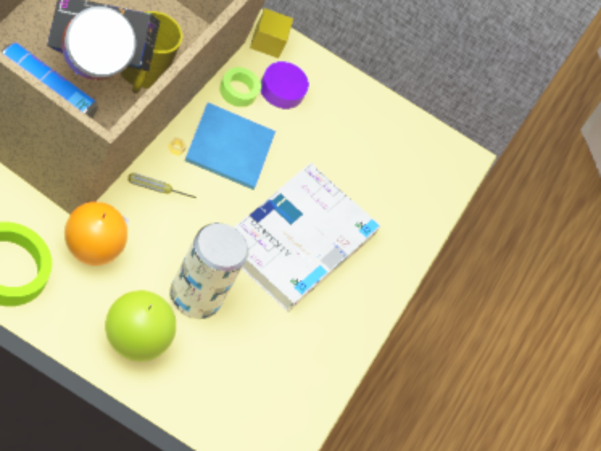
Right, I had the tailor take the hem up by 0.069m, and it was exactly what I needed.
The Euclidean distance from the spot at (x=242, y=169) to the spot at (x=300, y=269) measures 0.16m.
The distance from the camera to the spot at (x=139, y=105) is 2.59m.
